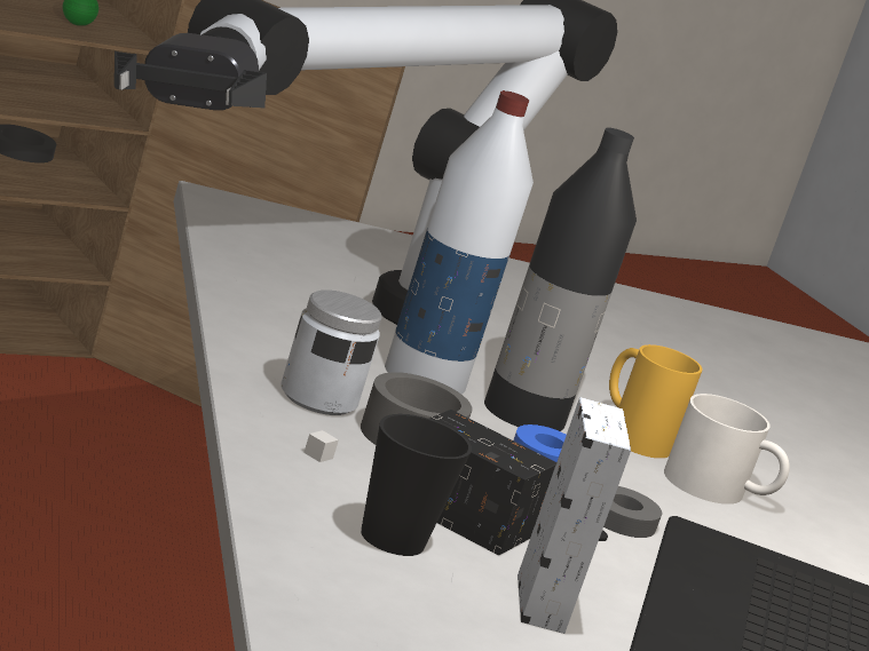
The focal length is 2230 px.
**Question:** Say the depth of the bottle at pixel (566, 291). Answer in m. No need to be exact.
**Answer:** 2.2

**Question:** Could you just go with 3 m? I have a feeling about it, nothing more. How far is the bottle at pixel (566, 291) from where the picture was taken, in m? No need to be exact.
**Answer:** 2.2

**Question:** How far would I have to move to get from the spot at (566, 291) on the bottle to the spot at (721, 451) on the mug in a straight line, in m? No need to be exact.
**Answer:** 0.2

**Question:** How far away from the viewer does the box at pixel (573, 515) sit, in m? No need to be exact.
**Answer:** 1.8

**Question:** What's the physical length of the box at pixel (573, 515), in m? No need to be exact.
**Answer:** 0.2

